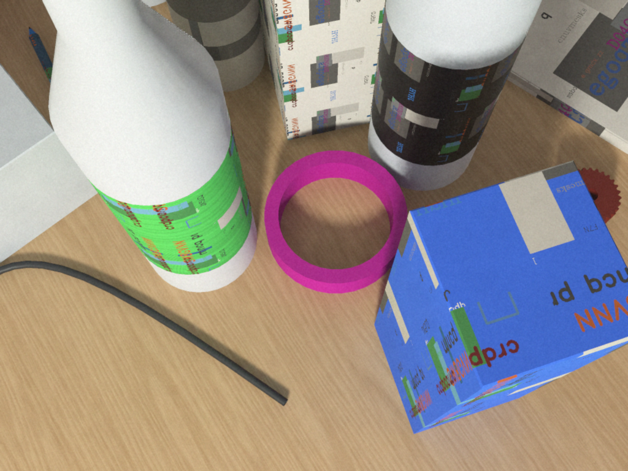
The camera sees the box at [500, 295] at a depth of 0.264 m.
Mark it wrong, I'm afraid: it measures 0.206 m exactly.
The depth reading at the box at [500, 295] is 0.206 m.
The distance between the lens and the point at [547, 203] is 0.216 m.
